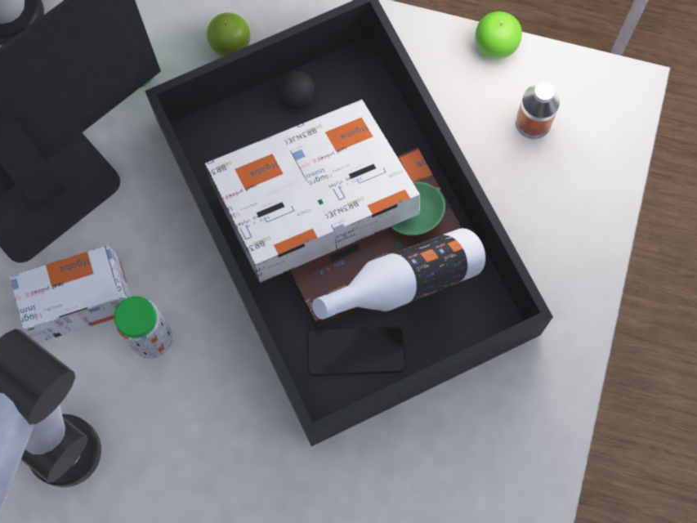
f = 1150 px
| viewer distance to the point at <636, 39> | 2.81 m |
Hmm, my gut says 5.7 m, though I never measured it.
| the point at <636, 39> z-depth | 2.81 m |
